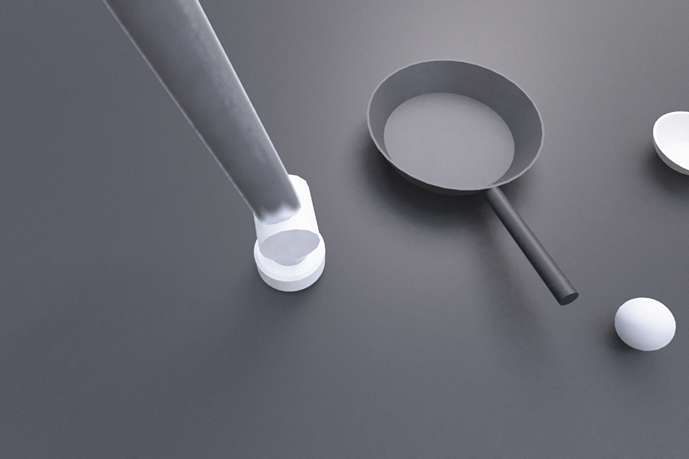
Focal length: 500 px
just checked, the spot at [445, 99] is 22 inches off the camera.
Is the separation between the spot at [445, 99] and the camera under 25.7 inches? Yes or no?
Yes
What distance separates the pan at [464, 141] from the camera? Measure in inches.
The camera is 20.7 inches from the pan at [464, 141].
